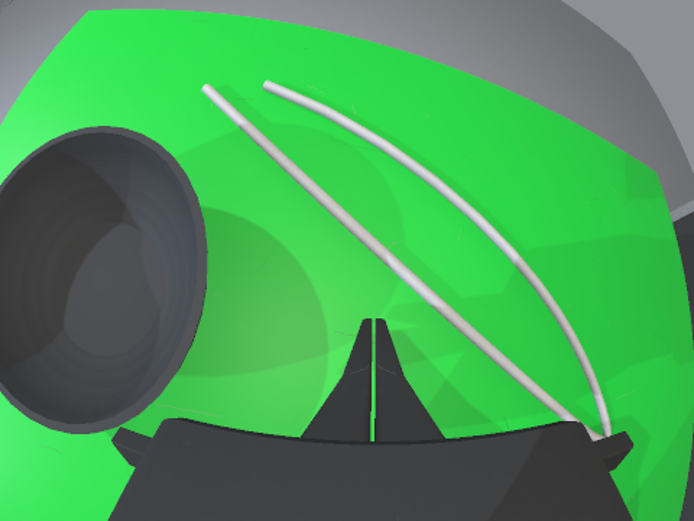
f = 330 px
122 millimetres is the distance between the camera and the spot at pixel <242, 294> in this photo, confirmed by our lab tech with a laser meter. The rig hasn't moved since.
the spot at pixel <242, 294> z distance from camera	122 millimetres
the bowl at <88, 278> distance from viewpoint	104 millimetres
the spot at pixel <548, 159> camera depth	187 millimetres
